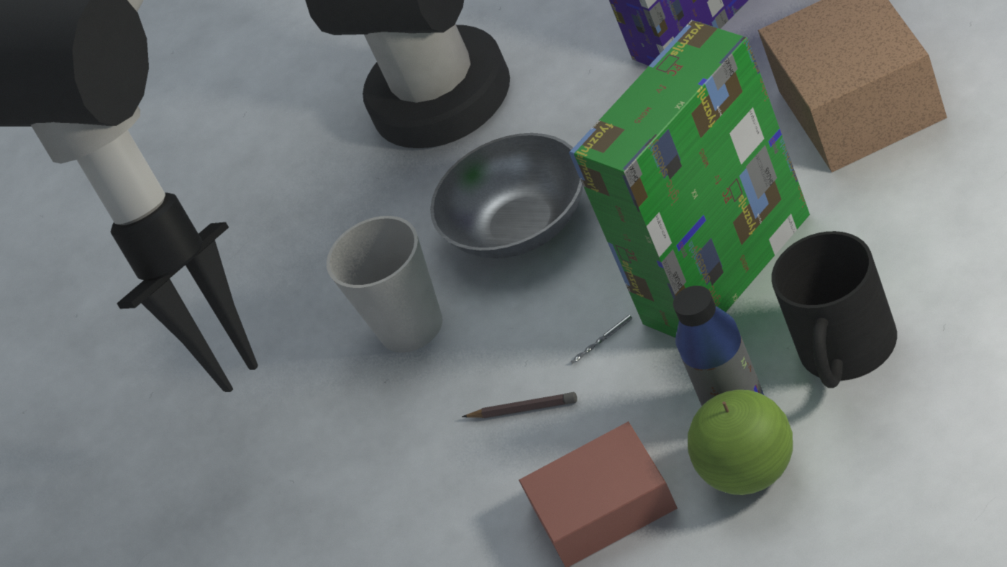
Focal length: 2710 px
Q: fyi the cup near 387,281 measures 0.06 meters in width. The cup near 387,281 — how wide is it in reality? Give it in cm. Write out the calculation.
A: True span = 6.0 cm (given)
Answer: 6.0 cm
